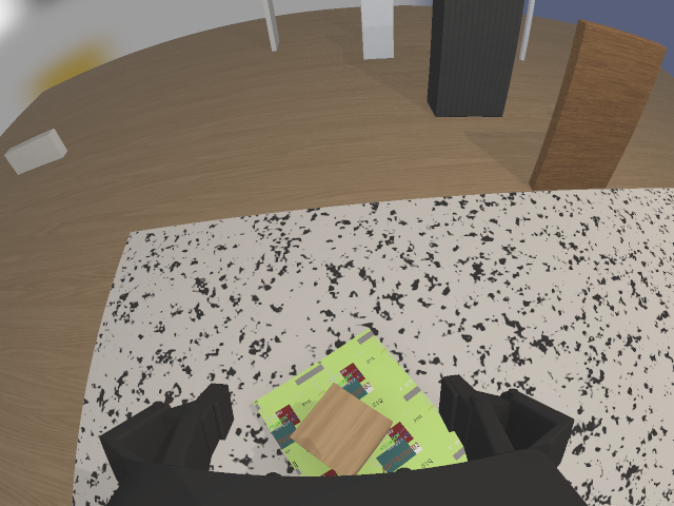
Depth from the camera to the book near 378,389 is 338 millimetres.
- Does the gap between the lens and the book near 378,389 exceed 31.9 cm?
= Yes
